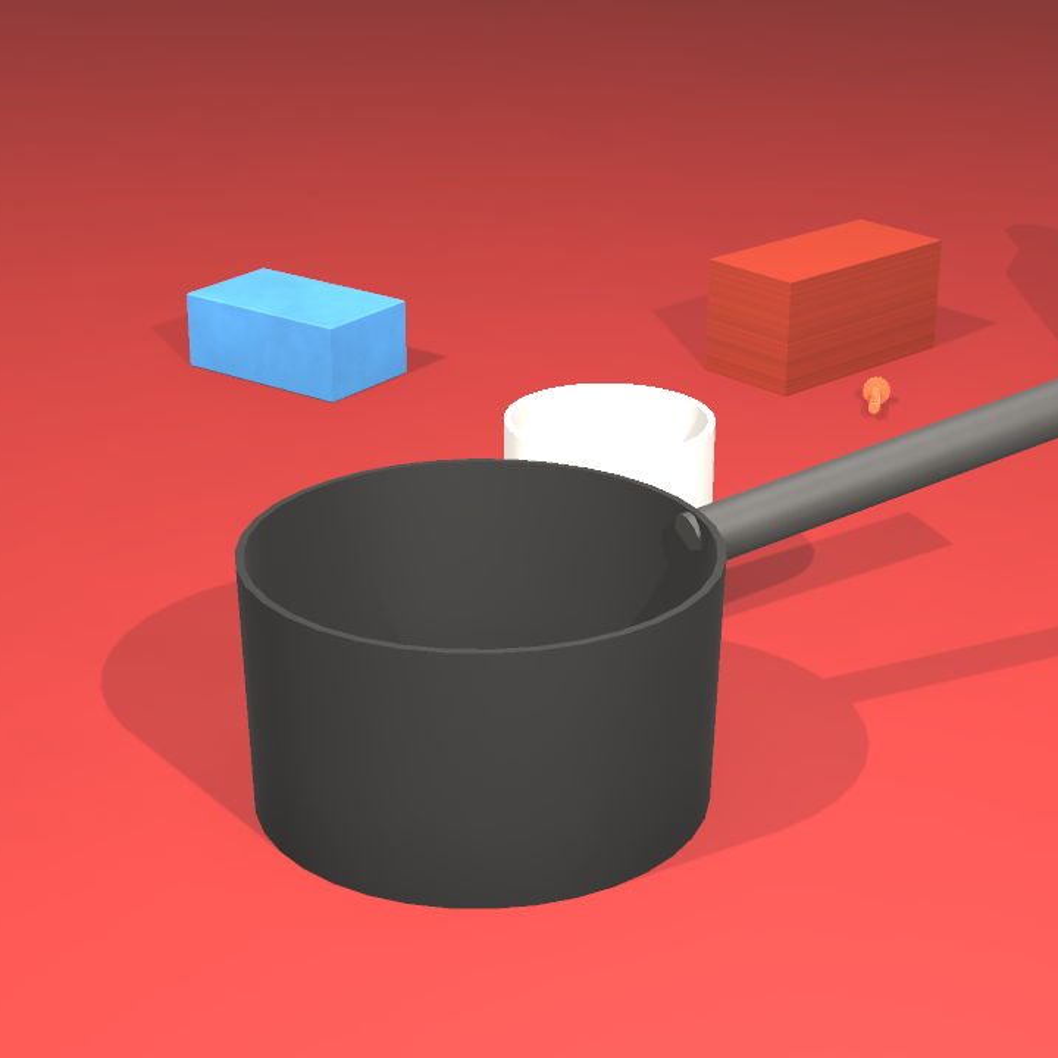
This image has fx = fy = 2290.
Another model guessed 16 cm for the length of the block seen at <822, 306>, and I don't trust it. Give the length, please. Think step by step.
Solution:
Depth: about 127.5 cm
Edge pixels: (706, 338), (938, 277)
Size in the image = sqrt((938 - 706)^2 + (338 - 277)^2) = 240 px
Real size = depth * size in the image / focal length = 127.5 * 240 / 2290 = 13.4 cm
